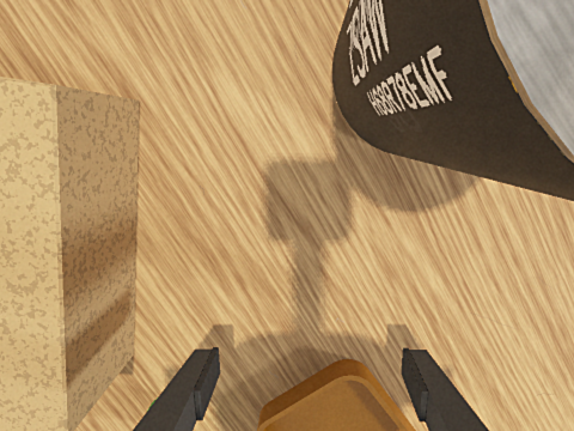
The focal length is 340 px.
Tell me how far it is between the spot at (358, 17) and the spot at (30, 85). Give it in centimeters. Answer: 8.9 cm.
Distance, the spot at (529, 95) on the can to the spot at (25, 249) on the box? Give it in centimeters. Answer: 13 cm.
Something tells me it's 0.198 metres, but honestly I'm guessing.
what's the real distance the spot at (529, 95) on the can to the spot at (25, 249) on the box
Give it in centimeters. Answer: 13 cm.
